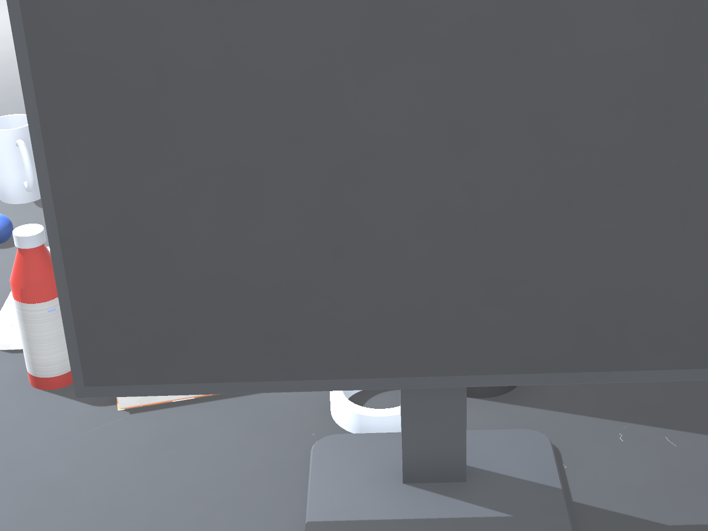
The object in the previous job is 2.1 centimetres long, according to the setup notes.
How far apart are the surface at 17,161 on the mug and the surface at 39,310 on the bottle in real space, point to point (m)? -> Approximately 0.514 metres.
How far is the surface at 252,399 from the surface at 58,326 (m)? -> Straight line: 0.207 metres.
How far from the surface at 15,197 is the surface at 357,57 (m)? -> About 0.927 metres, straight-line.
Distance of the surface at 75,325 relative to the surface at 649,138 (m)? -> Close to 0.468 metres.
